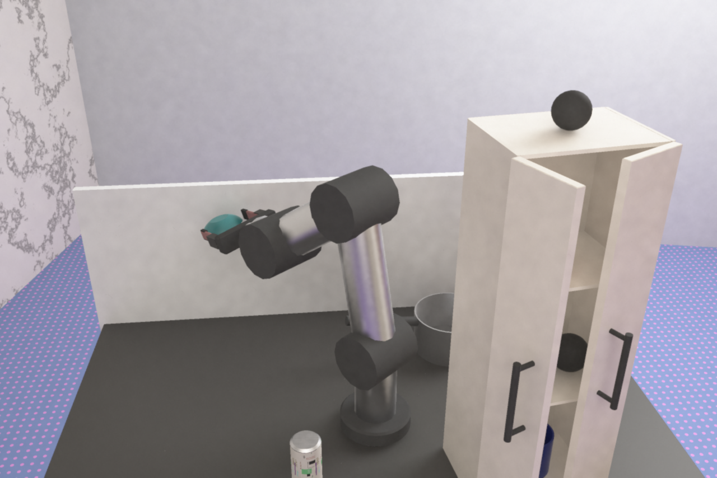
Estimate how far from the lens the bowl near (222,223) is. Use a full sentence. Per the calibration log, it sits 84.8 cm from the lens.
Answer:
Along the camera's viewing axis, the bowl near (222,223) is 84.8 cm out.
